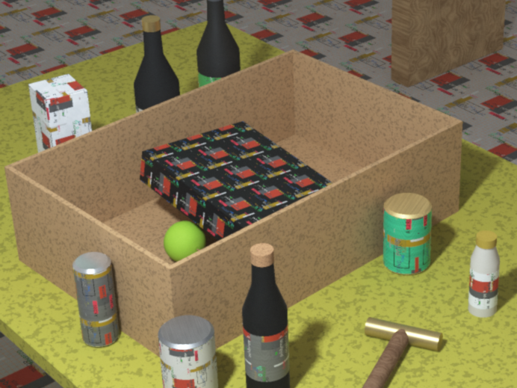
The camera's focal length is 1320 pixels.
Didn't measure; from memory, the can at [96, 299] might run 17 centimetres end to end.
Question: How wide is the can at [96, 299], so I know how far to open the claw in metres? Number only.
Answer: 0.05

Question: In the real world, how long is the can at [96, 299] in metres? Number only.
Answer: 0.14

